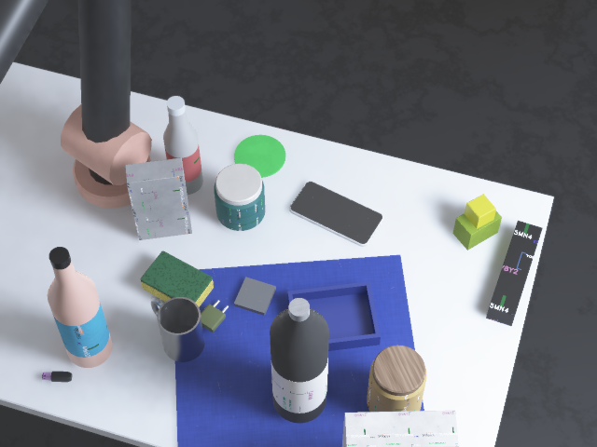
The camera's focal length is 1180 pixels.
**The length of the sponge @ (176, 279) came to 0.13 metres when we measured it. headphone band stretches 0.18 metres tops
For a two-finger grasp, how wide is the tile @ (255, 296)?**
0.07 metres

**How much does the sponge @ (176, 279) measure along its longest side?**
0.13 metres end to end.

